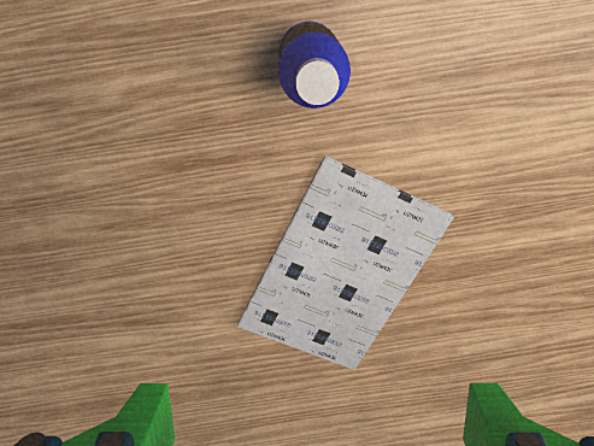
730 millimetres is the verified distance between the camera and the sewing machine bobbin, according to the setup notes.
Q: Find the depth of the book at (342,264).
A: About 602 millimetres.
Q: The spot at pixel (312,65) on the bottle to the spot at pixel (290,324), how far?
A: About 333 millimetres.
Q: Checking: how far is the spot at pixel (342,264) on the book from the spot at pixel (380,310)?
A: About 74 millimetres.
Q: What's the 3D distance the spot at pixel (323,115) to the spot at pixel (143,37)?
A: About 177 millimetres.
